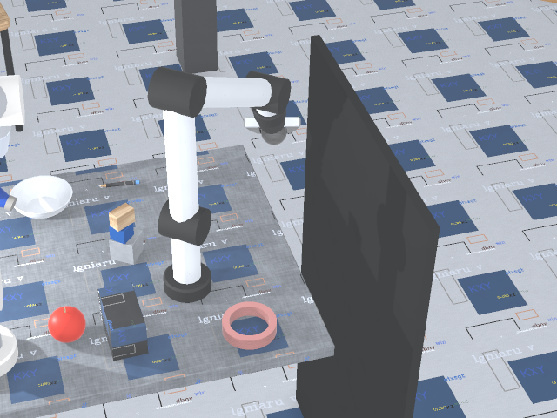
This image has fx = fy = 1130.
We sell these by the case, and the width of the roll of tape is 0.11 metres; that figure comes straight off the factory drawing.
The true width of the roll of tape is 0.11 metres.
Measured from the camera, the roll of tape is 2.27 metres away.
